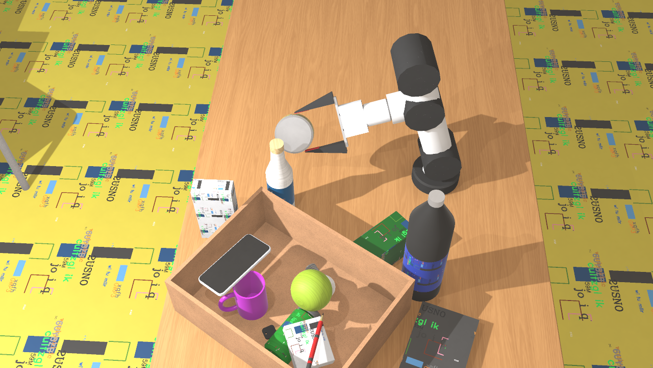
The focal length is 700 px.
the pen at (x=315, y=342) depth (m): 1.3
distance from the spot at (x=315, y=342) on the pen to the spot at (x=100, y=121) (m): 1.9
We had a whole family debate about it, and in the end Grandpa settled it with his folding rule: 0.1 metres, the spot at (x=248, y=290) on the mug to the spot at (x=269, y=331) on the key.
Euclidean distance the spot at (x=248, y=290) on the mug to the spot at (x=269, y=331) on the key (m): 0.1
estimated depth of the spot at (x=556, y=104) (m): 2.9
